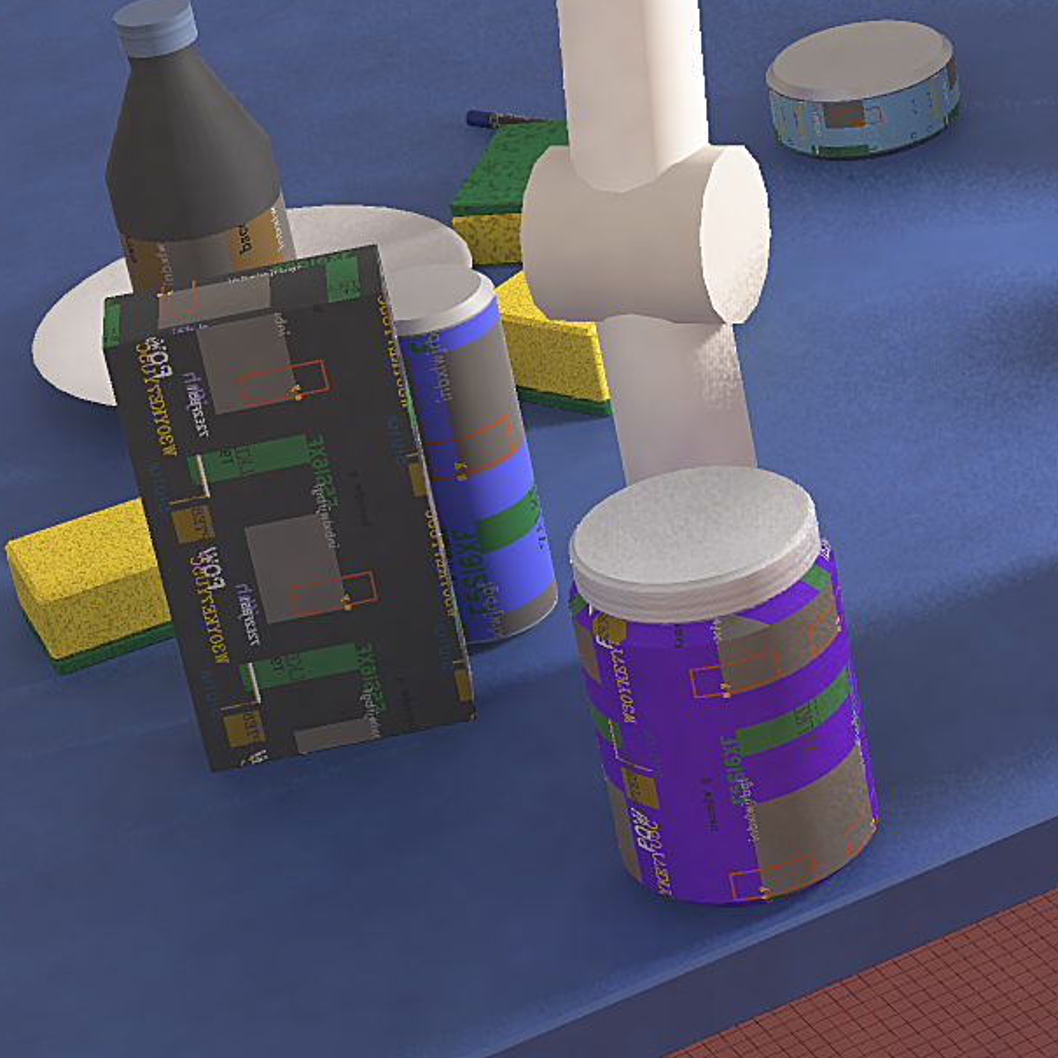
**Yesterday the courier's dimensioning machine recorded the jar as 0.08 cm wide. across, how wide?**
Roughly 0.08 metres. The 0.08 cm figure must have the wrong number or unit.

